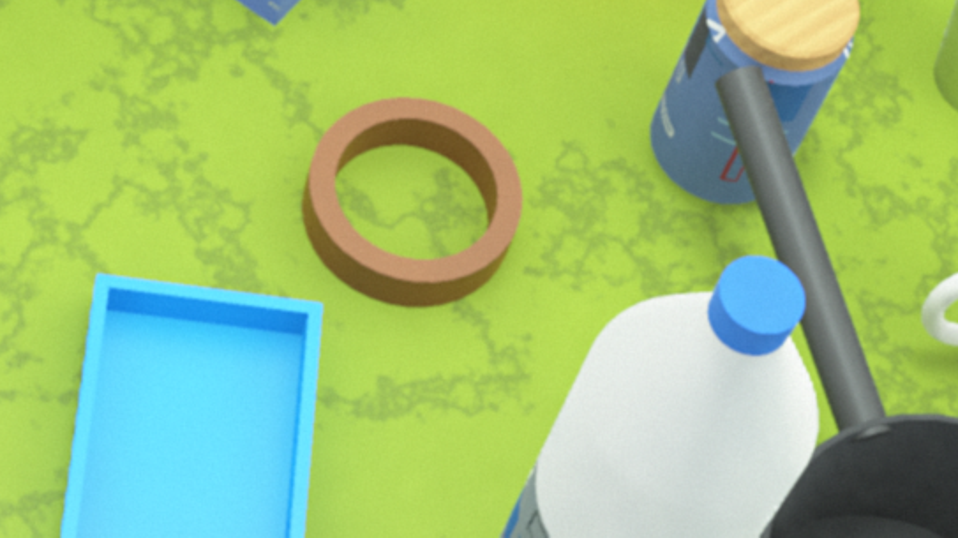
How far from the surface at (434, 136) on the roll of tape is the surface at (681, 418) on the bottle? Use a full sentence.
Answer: Measured in 3D, the distance from the surface at (681, 418) on the bottle to the surface at (434, 136) on the roll of tape is 0.37 m.
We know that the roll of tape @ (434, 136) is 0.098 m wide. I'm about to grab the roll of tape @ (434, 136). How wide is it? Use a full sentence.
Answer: The width of the roll of tape @ (434, 136) is 0.098 m.
